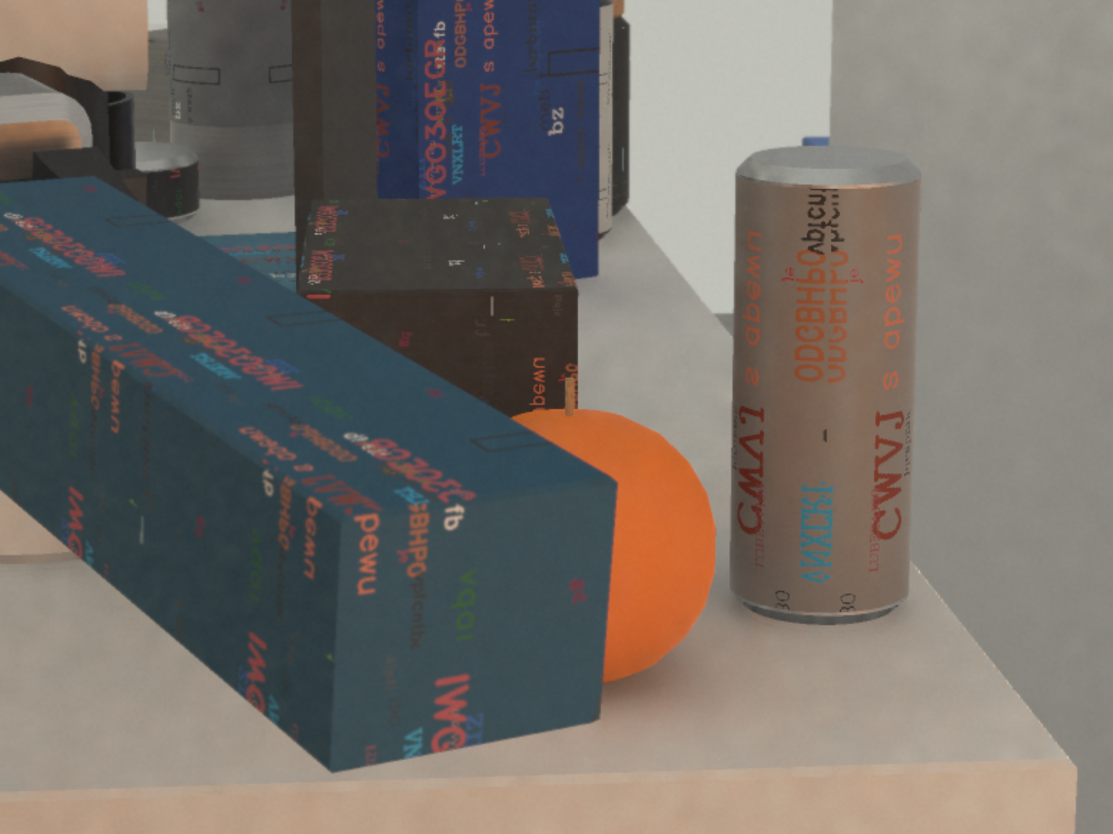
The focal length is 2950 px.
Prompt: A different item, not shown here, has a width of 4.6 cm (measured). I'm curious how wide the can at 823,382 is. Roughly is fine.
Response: about 5 cm

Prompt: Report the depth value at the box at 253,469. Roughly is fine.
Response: about 42 cm

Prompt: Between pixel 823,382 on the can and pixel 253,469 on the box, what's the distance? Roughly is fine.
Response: about 44 cm

